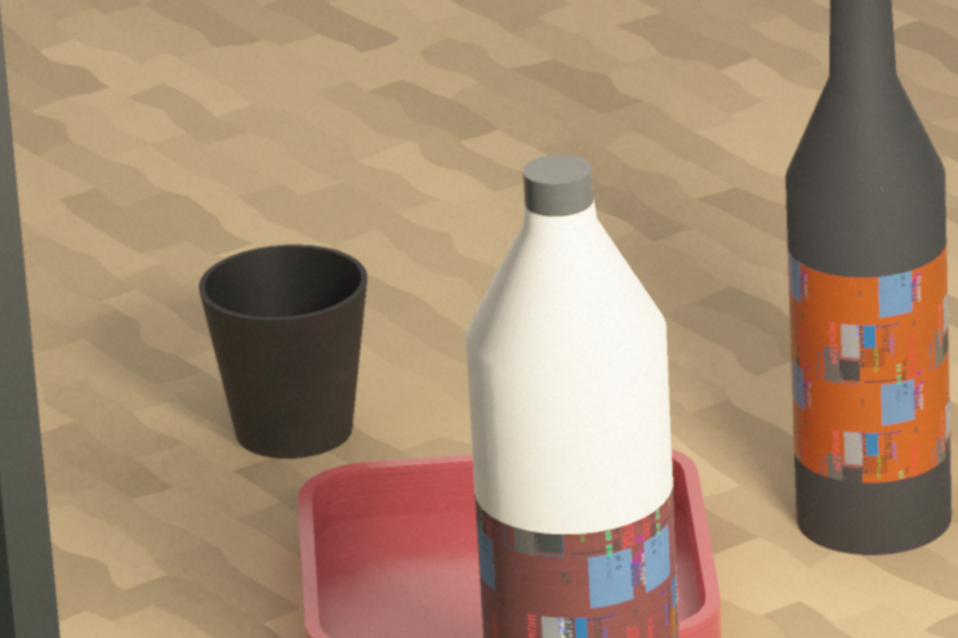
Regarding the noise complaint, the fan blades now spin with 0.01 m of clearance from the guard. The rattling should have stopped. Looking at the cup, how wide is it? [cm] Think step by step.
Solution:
Depth ≈ 315.9 cm
Endpoints: (214, 351), (360, 351)
Apparent size = 360 - 214 = 146 px
Focal length ≈ 6320 px
True size = depth · apparent size / focal length = 315.9 · 146 / 6320 = 7.3 cm
